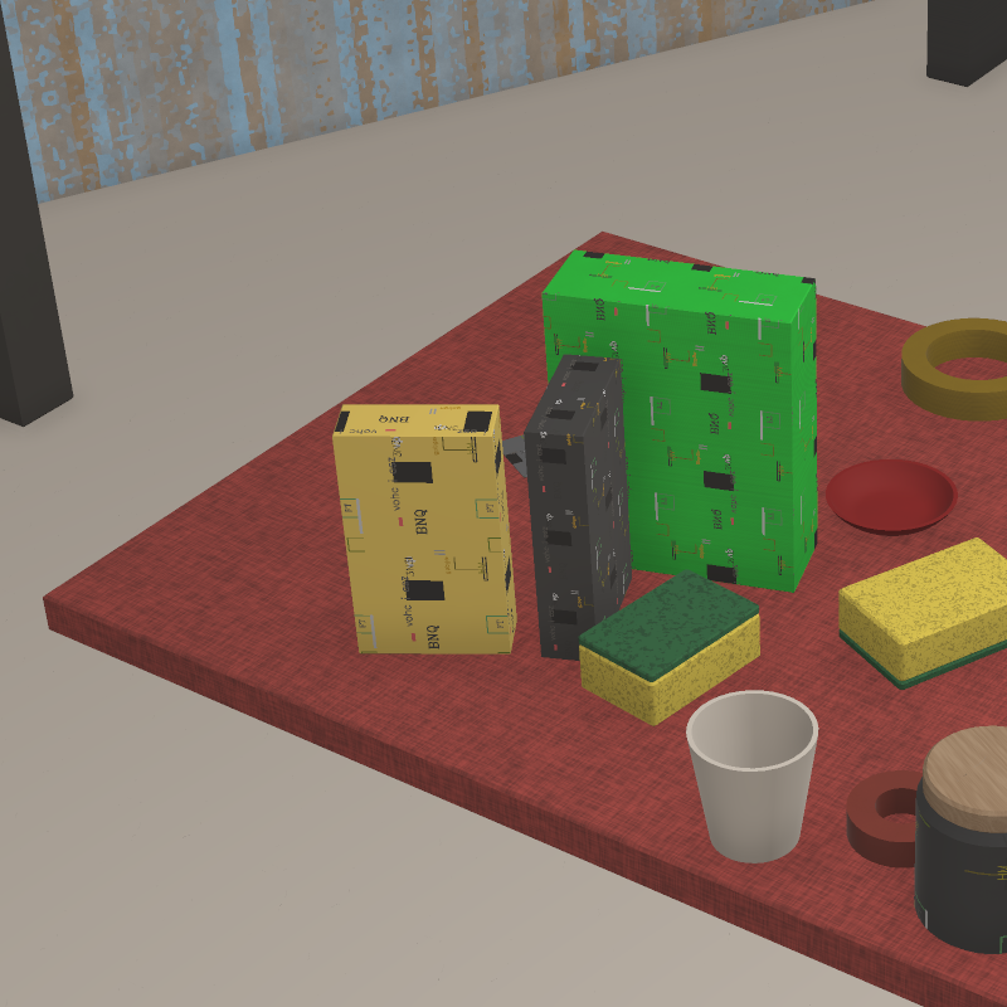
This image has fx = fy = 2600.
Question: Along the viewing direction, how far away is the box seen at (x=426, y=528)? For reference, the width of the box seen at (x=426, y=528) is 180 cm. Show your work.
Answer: 180 cm can't be right, so I'll go by the picture.
Real span ≈ 10.1 cm
Endpoints: (345, 536), (507, 522)
Span in pixels = sqrt((507 - 345)^2 + (536 - 522)^2) = 163 px
Distance = focal length * real span / span in pixels = 2600 * 10.1 / 163 = 161.1 cm
